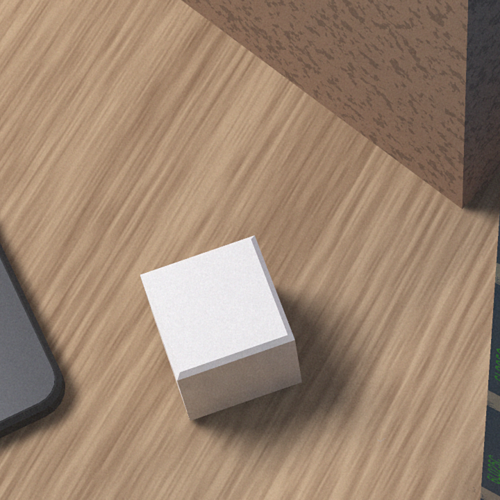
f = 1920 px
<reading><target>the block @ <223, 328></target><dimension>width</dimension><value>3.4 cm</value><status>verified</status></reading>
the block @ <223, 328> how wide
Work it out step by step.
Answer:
Real size = 3.4 cm (as stated)
There's nothing to calculate: the width is 3.4 cm.
